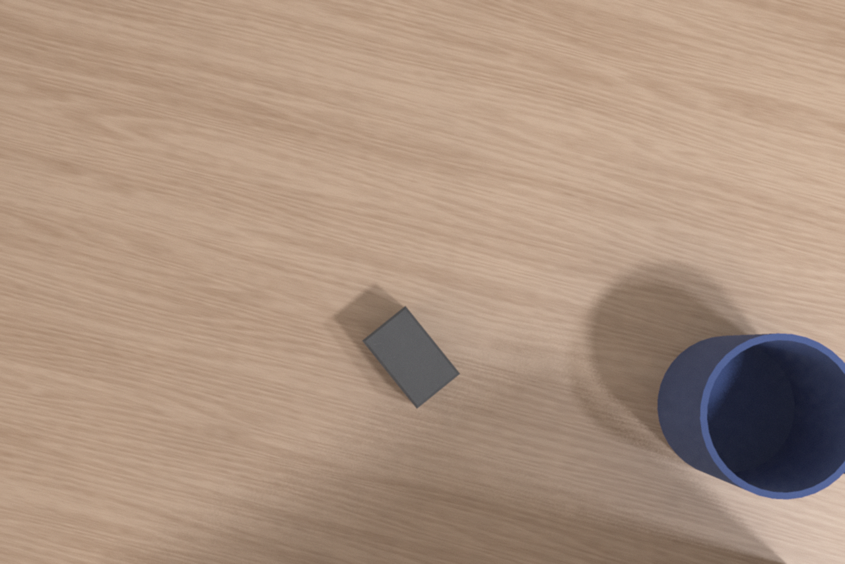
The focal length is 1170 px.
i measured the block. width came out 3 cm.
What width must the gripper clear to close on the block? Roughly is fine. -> 3 cm.
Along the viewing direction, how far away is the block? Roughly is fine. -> Approximately 64 cm.
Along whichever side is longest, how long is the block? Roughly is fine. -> Approximately 5 cm.
